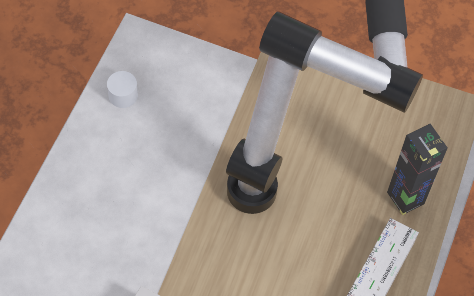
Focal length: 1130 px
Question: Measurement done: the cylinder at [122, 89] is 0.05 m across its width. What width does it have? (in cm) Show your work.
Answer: Real size ≈ 5.0 cm (from the question)
There's nothing to calculate: the width is 5.0 cm.
